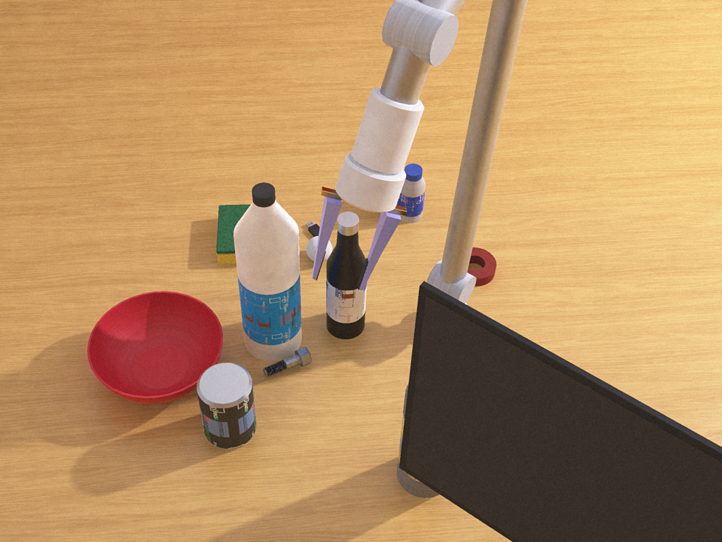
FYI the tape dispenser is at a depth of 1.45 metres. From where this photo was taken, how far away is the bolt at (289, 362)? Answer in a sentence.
Measured from the camera, the bolt at (289, 362) is 1.42 metres away.
